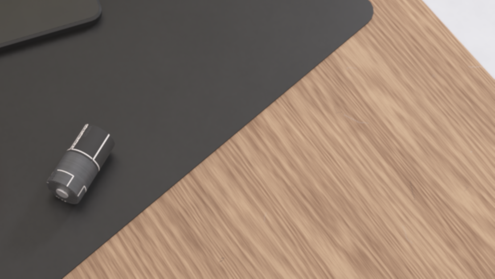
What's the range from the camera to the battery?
about 78.9 centimeters
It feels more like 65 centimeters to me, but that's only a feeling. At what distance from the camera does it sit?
about 78.9 centimeters
